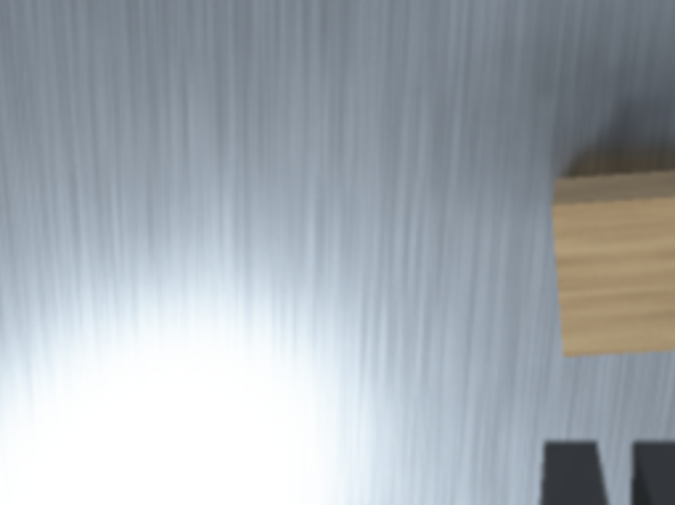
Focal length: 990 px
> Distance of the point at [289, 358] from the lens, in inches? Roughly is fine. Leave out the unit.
8
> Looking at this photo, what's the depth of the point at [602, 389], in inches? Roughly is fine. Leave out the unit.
8
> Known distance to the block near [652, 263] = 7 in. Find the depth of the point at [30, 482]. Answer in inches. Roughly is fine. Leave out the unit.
10
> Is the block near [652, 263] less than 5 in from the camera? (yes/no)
No
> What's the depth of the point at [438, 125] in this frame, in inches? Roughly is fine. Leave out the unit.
8
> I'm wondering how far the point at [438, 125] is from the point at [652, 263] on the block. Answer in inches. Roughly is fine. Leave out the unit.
2
